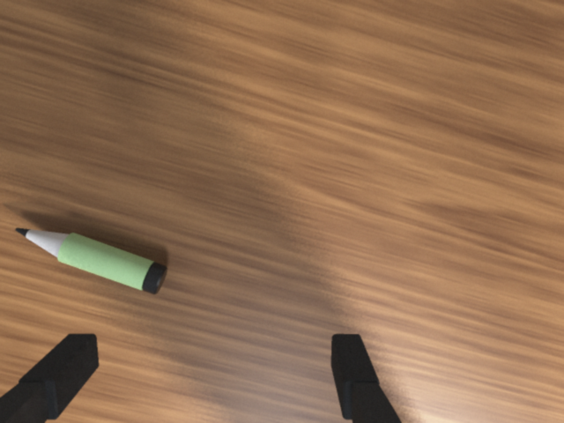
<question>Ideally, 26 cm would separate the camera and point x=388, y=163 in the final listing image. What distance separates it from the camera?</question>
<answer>23.3 cm</answer>
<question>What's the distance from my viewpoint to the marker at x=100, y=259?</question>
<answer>21.6 cm</answer>
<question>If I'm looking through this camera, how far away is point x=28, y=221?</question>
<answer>22.9 cm</answer>
